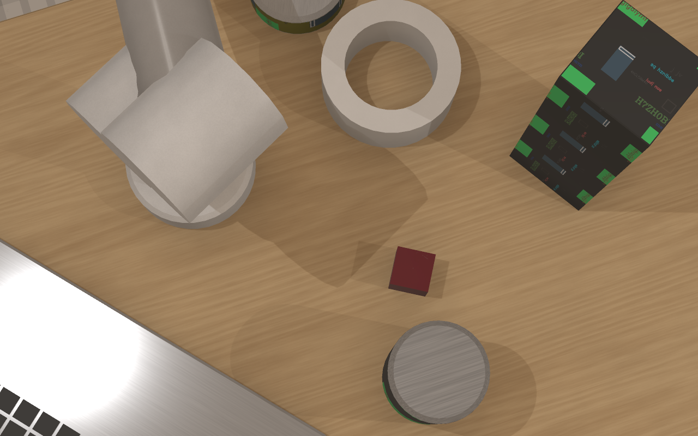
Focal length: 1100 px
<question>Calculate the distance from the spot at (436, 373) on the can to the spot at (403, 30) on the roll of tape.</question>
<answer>I get 11.8 inches.</answer>
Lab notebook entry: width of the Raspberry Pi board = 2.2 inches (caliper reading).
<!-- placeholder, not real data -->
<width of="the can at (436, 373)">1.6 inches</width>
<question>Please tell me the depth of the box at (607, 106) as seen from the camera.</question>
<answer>28.2 inches from the camera.</answer>
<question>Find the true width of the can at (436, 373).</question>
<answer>My estimate is 3.1 inches.</answer>
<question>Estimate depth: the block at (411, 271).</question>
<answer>Approximately 34.8 inches.</answer>
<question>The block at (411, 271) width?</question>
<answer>Around 1.2 inches across.</answer>
